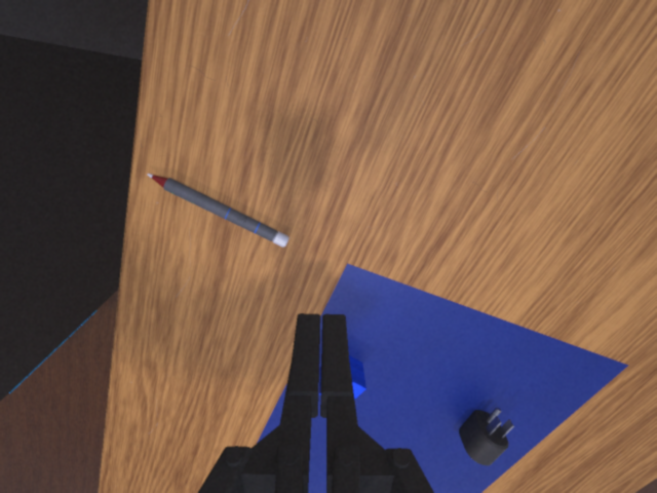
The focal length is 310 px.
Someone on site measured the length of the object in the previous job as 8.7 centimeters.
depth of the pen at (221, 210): 19.4 centimeters
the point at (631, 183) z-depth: 19.7 centimeters
